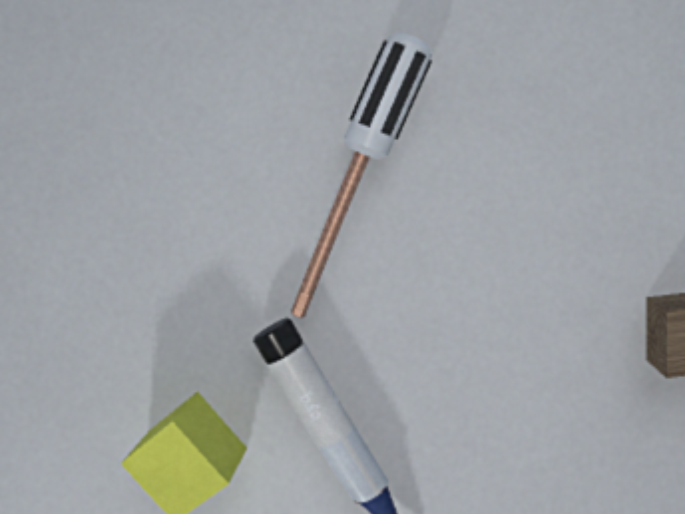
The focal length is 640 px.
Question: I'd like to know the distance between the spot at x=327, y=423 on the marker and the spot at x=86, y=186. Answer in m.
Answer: 0.146

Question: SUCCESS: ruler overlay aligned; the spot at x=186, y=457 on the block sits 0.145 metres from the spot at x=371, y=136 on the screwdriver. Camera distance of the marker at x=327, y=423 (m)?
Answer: 0.254

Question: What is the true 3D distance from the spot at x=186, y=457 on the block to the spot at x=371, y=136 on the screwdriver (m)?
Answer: 0.145

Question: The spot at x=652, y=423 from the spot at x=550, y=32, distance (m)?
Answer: 0.178

